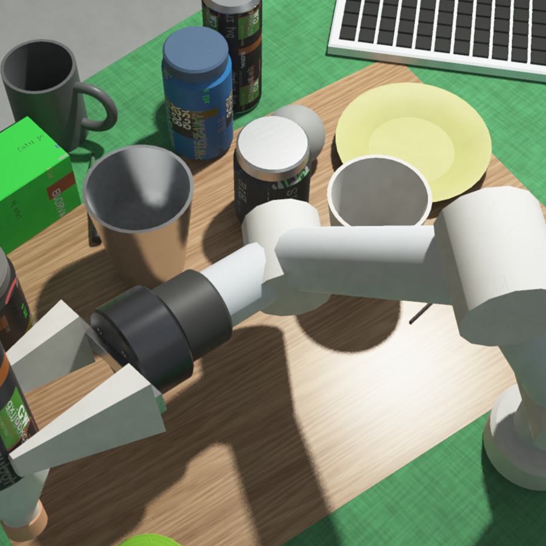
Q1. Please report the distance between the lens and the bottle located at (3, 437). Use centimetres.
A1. Around 61 centimeters.

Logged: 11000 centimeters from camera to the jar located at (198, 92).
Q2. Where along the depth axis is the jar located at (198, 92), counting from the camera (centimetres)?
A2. About 83.8 centimeters, going by the photo. Is 11000 centimeters a typo?

